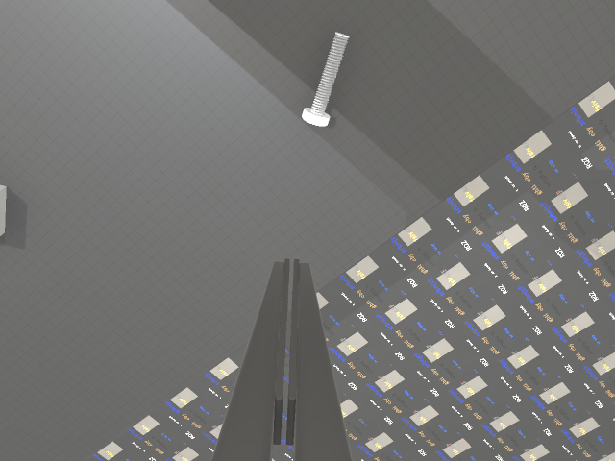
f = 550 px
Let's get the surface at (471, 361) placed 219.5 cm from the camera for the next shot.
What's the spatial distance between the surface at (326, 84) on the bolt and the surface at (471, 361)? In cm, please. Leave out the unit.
120.3
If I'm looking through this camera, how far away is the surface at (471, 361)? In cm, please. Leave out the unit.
141.7
